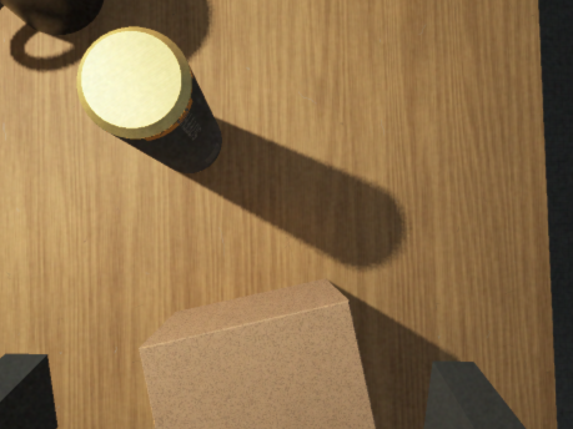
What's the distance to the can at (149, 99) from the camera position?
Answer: roughly 17.5 cm
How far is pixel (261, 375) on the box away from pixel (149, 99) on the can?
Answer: roughly 16 cm
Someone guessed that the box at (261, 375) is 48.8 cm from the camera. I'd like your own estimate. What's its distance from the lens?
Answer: roughly 21.9 cm
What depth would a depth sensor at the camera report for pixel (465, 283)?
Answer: roughly 31.8 cm
